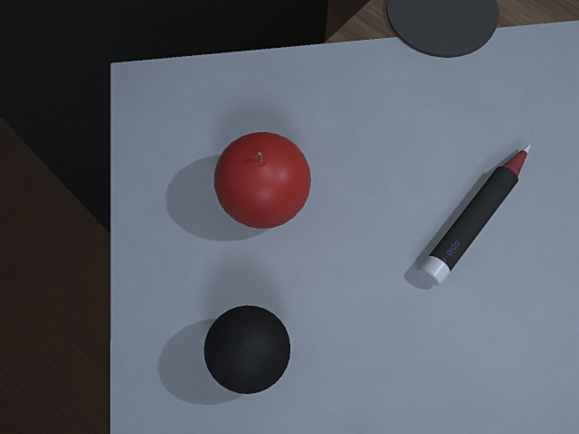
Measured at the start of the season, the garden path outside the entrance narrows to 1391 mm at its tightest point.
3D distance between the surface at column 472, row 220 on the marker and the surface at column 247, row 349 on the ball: 191 mm
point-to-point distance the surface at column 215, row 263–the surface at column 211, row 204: 48 mm
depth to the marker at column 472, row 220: 412 mm
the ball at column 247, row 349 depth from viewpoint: 343 mm
